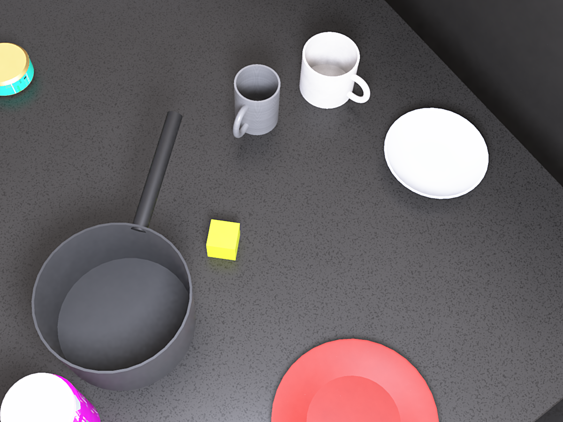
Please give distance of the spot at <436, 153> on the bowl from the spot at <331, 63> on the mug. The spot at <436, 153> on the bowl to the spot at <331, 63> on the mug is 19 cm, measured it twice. 19 cm
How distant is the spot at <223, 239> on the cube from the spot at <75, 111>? 28 cm
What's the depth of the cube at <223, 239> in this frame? 84.2 cm
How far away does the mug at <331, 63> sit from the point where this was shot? 99 cm
